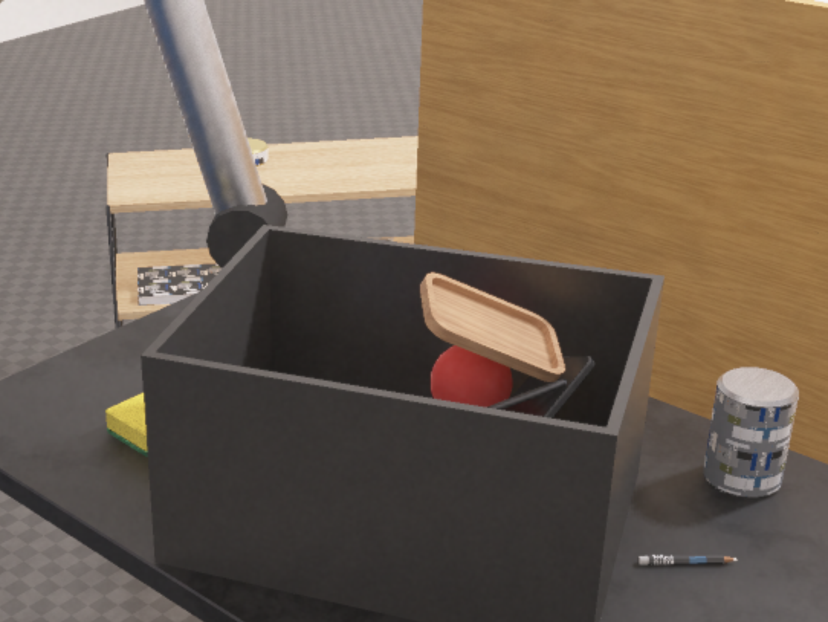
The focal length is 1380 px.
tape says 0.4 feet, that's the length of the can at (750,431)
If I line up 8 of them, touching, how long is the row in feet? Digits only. 3.2
